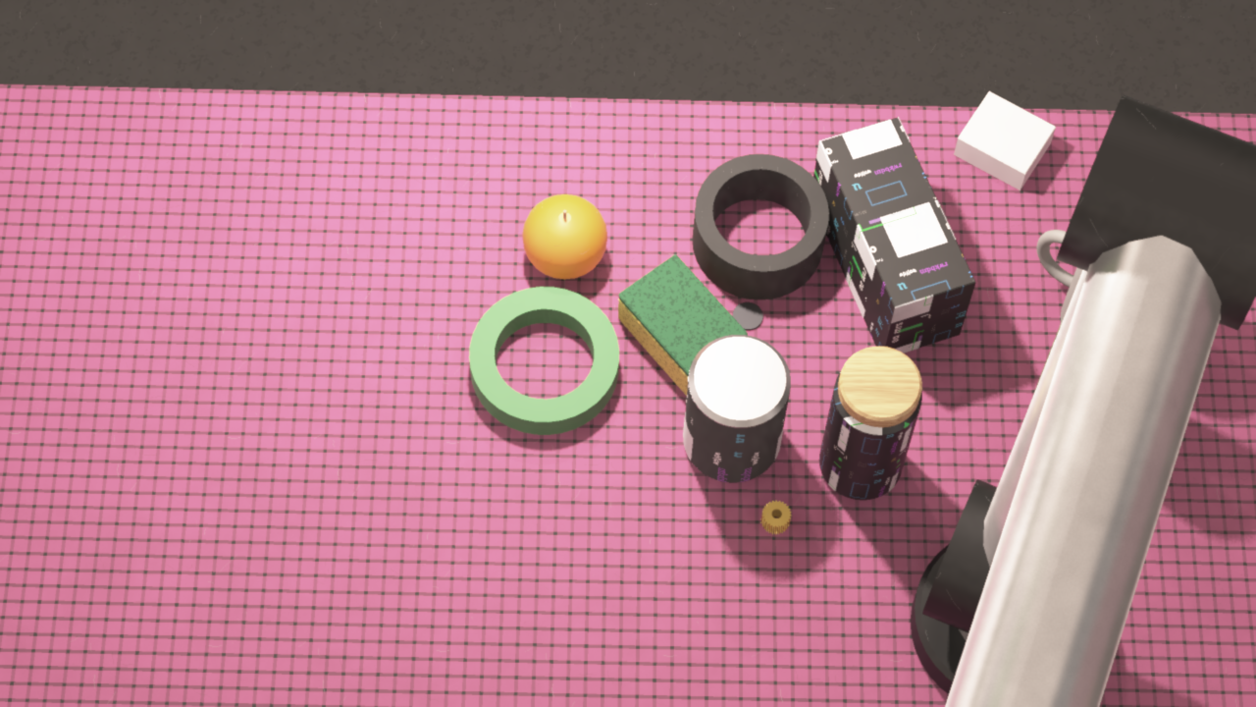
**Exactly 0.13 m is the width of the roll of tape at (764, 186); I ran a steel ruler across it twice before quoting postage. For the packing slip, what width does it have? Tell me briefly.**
0.13 m, as you mentioned.

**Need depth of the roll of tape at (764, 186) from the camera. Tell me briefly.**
Depth: 2.57 m.

